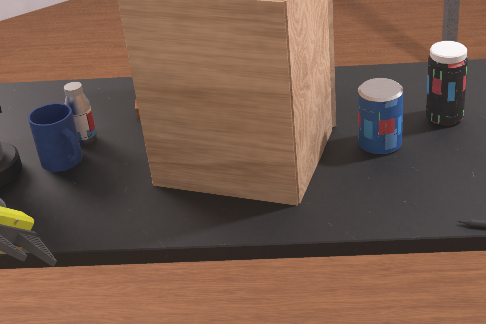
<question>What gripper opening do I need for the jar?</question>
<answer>~0.2ft.</answer>
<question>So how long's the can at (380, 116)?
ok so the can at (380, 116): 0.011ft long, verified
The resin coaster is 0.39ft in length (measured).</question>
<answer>About 0.4ft, going by the photo. Is 0.011ft a typo?</answer>
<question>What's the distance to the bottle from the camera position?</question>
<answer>~4.4ft.</answer>
